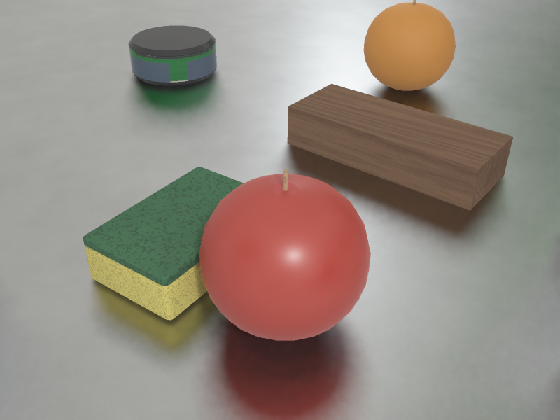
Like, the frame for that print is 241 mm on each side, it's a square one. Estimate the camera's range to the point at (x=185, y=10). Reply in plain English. The depth is 804 mm.
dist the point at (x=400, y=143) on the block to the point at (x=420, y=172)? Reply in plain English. About 24 mm.
